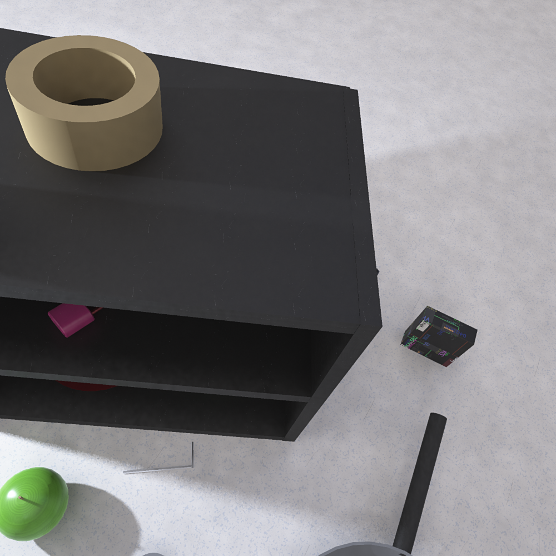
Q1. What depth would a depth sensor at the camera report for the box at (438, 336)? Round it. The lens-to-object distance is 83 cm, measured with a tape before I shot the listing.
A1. 83 cm

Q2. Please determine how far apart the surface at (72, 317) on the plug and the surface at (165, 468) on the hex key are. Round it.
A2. 30 cm

